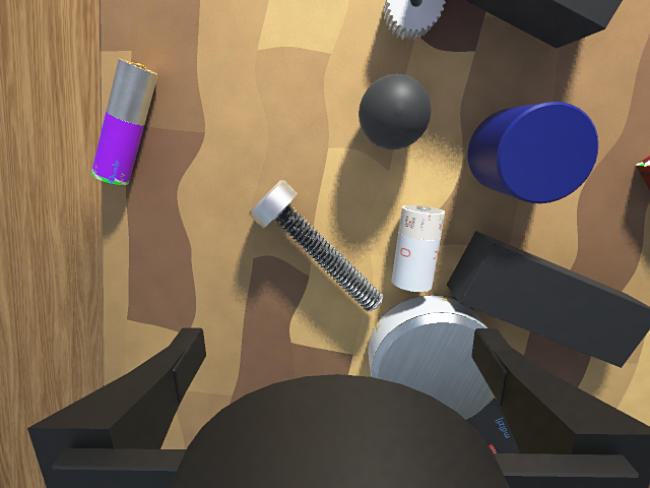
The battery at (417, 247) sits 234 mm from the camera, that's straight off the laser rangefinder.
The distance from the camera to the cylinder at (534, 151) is 194 mm.
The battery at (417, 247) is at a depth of 234 mm.
